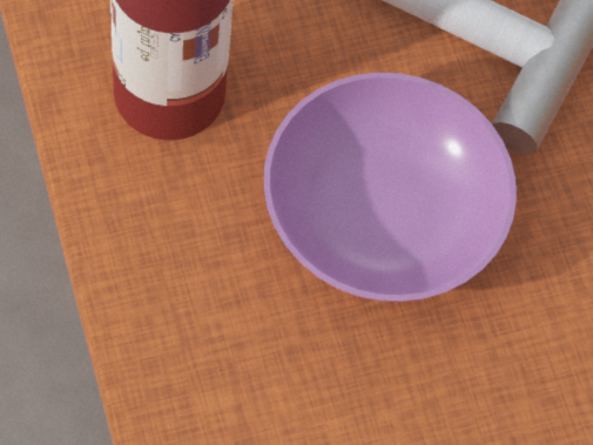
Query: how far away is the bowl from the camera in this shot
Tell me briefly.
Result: The depth is 105cm.
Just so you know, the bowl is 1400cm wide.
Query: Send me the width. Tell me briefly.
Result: Roughly 13cm. The 1400cm figure must have the wrong number or unit.
